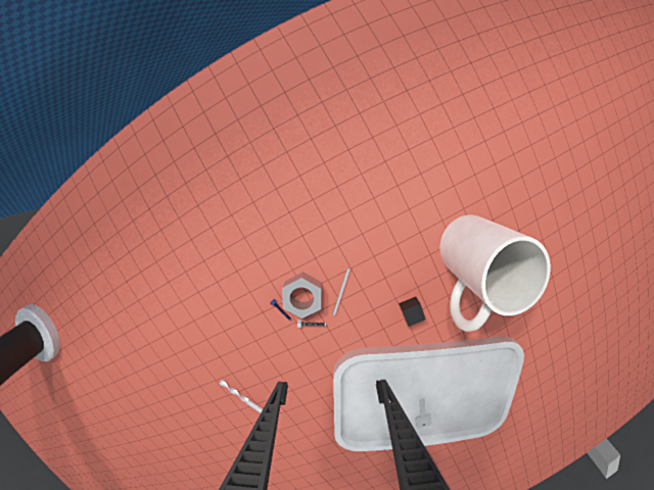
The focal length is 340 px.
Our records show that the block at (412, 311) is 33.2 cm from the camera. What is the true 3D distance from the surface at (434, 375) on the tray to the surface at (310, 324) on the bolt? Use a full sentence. The 3D distance between the surface at (434, 375) on the tray and the surface at (310, 324) on the bolt comes to 16.6 cm.
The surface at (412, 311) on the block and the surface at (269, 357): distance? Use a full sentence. The vector from the surface at (412, 311) on the block to the surface at (269, 357) has a length of 17 cm.
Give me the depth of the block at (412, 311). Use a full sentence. The distance from the camera to the block at (412, 311) is 33.2 cm.
